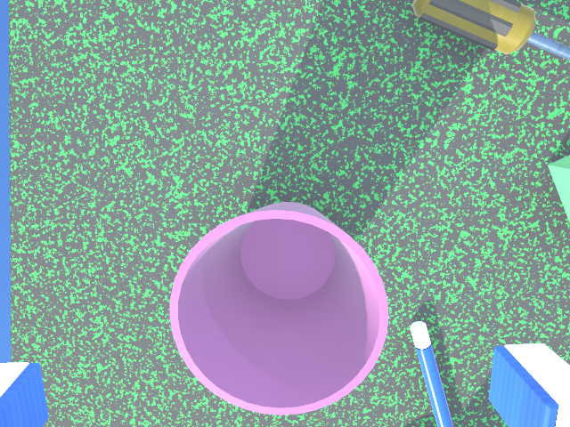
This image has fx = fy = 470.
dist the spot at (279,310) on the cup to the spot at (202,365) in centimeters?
6.7cm
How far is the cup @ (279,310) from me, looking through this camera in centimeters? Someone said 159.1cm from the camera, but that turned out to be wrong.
23.4cm
